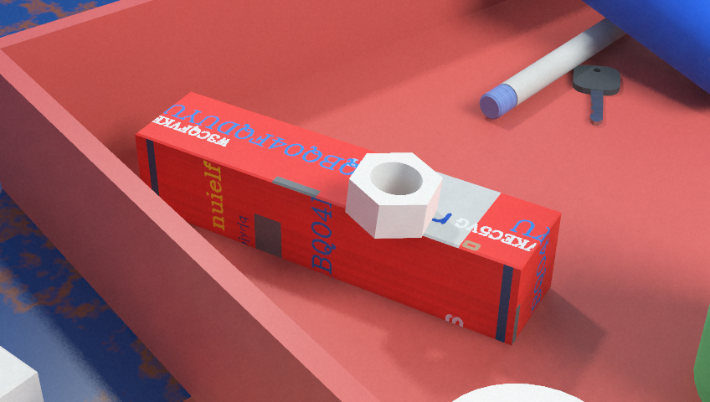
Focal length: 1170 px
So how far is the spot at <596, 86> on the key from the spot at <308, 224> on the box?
about 209 millimeters
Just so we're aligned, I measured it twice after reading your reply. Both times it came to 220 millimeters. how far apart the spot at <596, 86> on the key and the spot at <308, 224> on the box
220 millimeters
